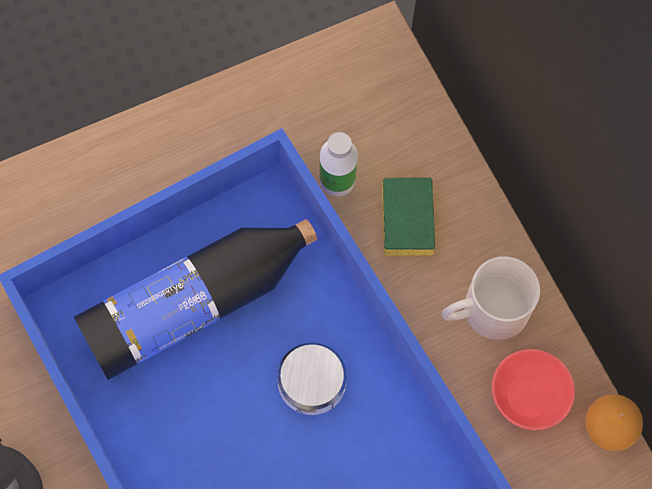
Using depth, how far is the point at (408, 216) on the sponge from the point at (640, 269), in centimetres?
roughly 31 centimetres
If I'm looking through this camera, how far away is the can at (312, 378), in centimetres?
157 centimetres or so.
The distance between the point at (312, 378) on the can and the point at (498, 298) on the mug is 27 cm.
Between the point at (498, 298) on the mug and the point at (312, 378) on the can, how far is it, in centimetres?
27 centimetres
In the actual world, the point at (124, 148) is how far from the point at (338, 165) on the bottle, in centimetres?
I get 31 centimetres.
